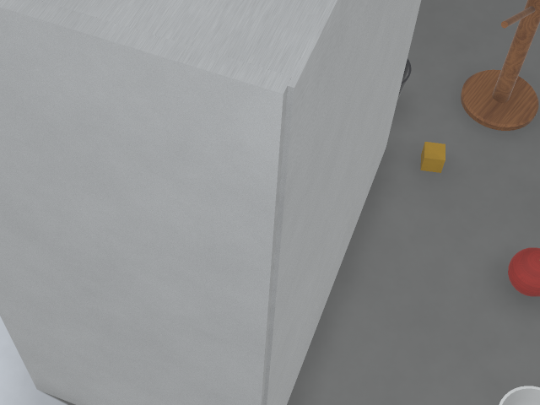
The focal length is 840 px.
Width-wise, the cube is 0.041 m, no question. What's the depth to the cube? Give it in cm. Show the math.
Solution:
Real size = 4.1 cm (your figure)
Edge pixels: (421, 155), (444, 158)
Apparent size = √((444 − 421)² + (158 − 155)²) = 23 px
Distance = focal length × real size / apparent size = 840 × 4.1 / 23 = 149.7 cm
